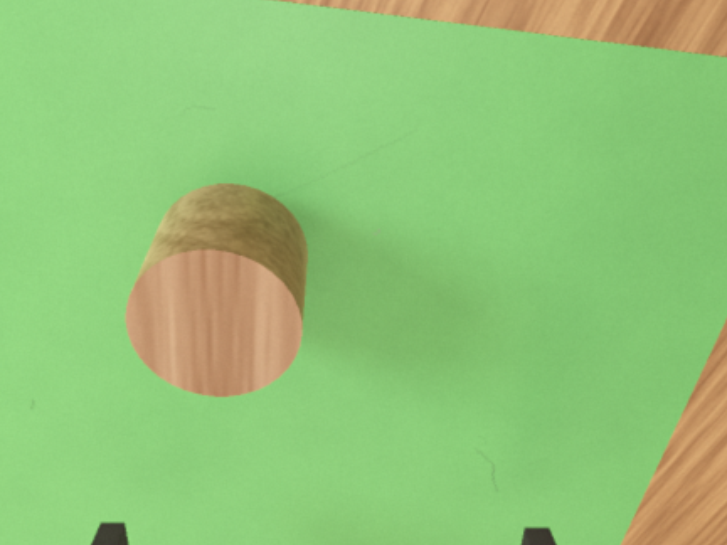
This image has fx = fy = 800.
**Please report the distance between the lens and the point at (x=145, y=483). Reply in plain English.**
Close to 0.155m.

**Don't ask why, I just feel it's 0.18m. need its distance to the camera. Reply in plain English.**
Roughly 0.155m from the viewpoint.

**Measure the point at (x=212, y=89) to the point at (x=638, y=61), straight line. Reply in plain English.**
Roughly 0.06m.

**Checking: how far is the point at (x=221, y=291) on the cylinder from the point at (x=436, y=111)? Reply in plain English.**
Roughly 0.041m.

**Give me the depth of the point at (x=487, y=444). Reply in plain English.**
0.151m, roughly.

